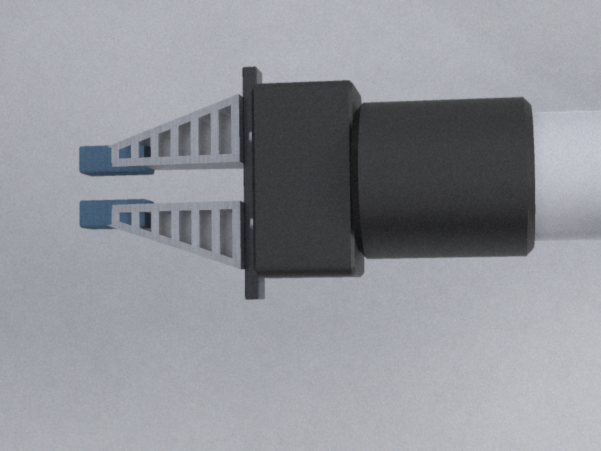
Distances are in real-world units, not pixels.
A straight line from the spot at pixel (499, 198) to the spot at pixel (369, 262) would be 24 centimetres long.
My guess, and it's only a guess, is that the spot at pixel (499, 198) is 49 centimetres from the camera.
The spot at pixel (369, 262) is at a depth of 70 centimetres.
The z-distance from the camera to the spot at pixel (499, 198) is 47 centimetres.
